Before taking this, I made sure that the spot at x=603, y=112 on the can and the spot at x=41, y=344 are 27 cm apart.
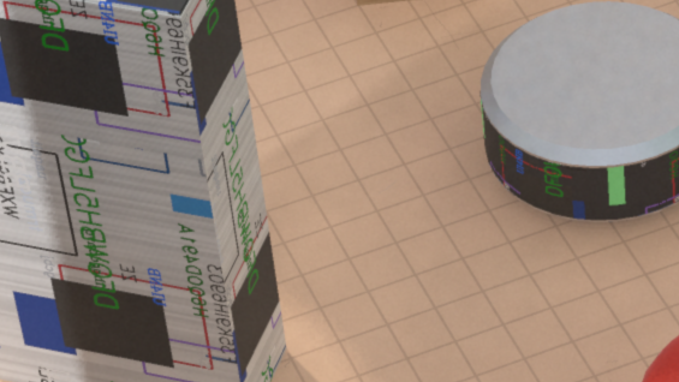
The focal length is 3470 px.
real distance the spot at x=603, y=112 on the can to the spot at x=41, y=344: 27 cm
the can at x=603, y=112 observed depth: 154 cm
